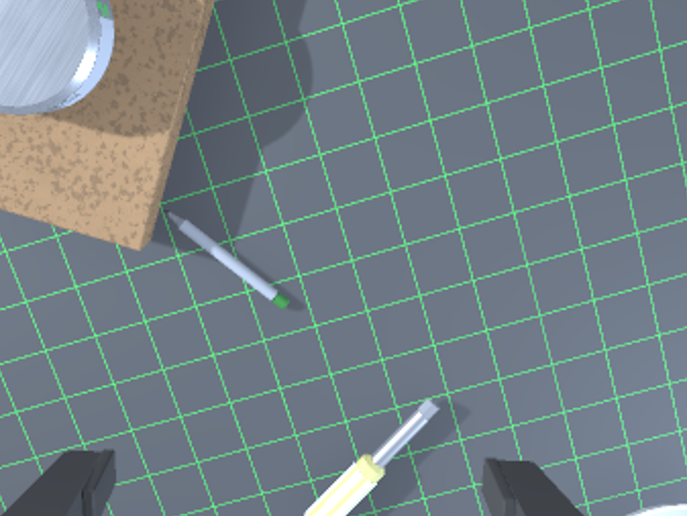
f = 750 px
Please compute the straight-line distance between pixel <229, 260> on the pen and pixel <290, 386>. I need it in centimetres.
8.9 cm

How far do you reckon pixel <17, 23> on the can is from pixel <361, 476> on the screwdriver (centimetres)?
Estimated: 31.3 cm.

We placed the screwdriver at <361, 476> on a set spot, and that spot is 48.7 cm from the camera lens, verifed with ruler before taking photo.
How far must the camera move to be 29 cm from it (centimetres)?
It works out to 19.7 cm.

